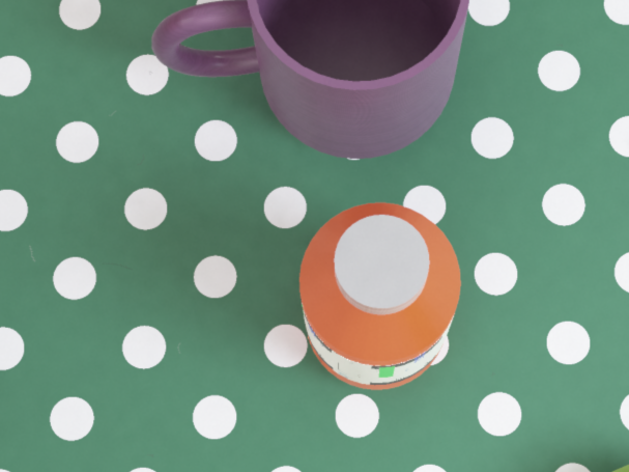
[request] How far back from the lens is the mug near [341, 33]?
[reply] 0.683 m.
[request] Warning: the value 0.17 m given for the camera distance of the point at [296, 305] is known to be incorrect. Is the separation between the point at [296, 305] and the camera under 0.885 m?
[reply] Yes.
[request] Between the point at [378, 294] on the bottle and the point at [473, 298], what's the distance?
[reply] 0.123 m.
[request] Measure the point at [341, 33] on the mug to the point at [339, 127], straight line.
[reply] 0.063 m.
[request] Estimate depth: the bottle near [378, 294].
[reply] 0.548 m.
